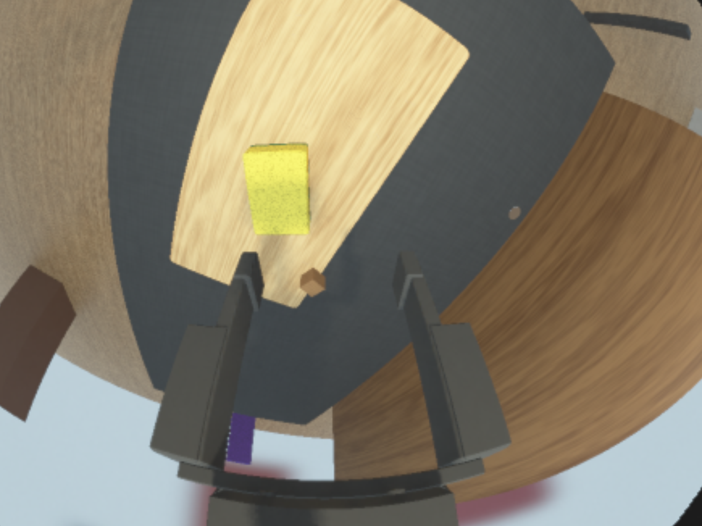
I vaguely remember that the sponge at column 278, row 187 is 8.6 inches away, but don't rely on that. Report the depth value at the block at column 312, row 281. Along the camera's viewing axis, the block at column 312, row 281 is 16.3 inches out.
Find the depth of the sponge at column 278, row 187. The sponge at column 278, row 187 sits 11.8 inches from the camera.
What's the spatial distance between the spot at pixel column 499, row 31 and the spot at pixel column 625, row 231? The straight-line distance between the spot at pixel column 499, row 31 and the spot at pixel column 625, row 231 is 14.9 inches.
